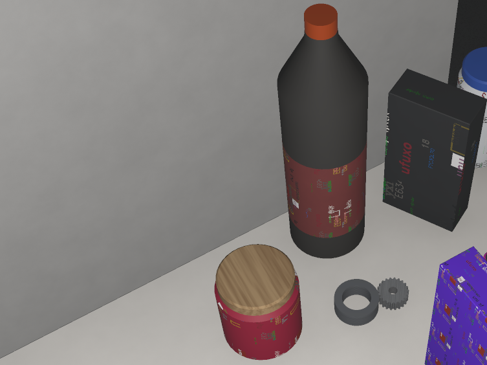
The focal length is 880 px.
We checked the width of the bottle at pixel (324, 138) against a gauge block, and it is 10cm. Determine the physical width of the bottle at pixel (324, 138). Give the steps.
Real size = 10.0 cm (given)
Answer: 10.0 cm
